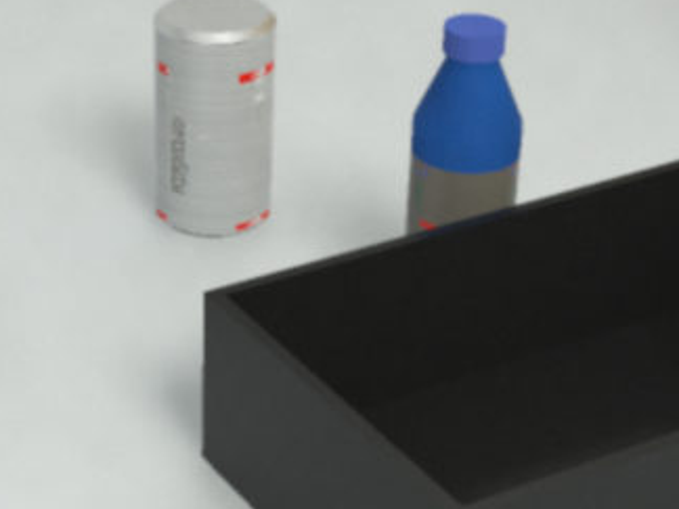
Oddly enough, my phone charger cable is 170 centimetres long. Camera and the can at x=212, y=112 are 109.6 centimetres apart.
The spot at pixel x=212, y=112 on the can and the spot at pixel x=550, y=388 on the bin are 23.4 centimetres apart.
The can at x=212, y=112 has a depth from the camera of 109.6 centimetres.
